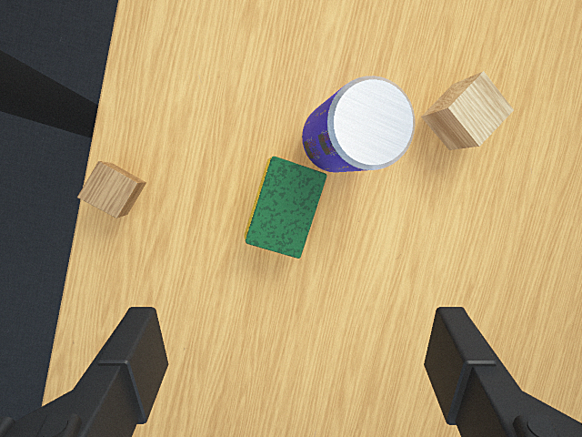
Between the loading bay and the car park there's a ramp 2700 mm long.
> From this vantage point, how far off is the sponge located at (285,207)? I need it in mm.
Looks like 354 mm.
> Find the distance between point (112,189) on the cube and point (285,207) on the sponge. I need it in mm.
Estimated: 158 mm.
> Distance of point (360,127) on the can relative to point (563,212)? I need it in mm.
Somewhere around 336 mm.
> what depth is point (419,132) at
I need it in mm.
Approximately 411 mm.
